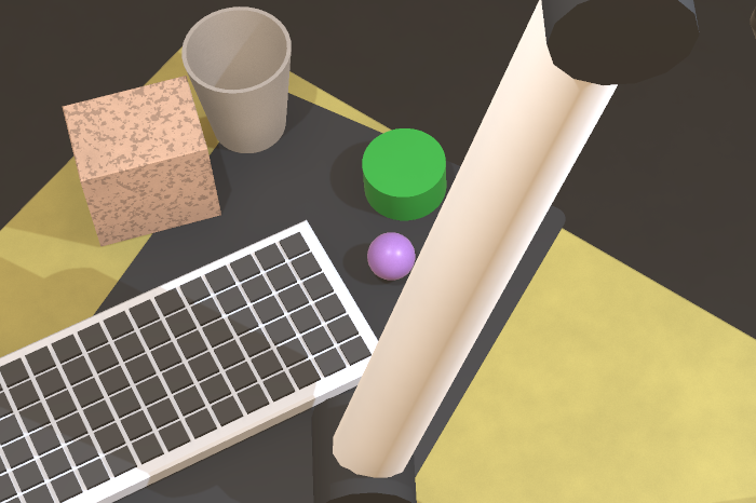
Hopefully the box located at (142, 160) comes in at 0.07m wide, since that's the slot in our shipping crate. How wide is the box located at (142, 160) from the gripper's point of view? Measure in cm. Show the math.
Depth: about 127.4 cm
Edge pixels: (79, 177), (206, 145)
Size in pixels = sqrt((206 - 79)^2 + (177 - 145)^2) = 131 px
Focal length: about 1880 px
Real size = depth * size in pixels / focal length = 127.4 * 131 / 1880 = 8.9 cm
